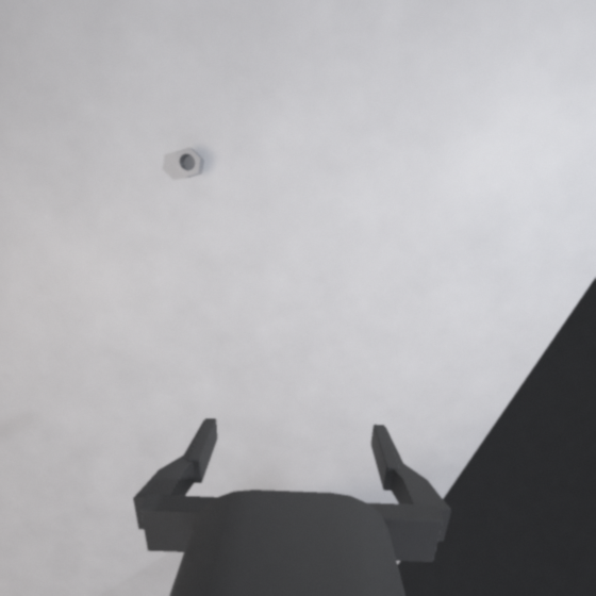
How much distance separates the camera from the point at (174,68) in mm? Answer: Approx. 304 mm
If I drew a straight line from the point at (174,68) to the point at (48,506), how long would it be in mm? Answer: Approx. 660 mm
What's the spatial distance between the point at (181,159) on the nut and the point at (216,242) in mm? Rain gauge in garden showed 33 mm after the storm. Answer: Approx. 93 mm
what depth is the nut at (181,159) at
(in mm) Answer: Approx. 322 mm
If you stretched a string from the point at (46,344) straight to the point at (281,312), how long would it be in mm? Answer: Approx. 316 mm
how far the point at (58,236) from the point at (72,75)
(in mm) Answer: Approx. 171 mm
